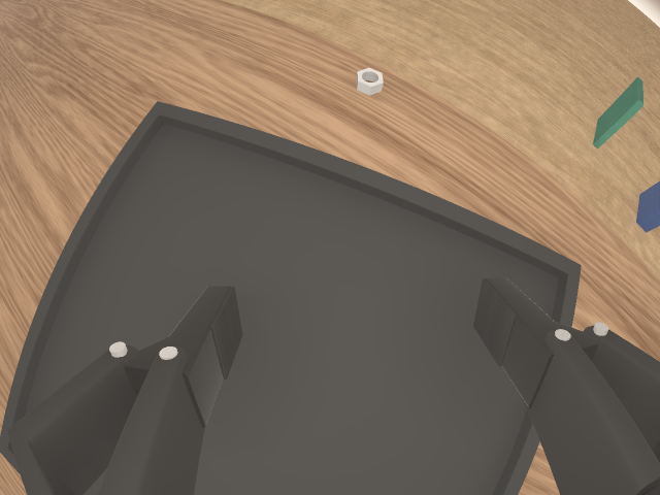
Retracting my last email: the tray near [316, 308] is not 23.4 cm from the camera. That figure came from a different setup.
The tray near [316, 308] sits 12.4 cm from the camera.
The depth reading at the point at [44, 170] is 14.4 cm.
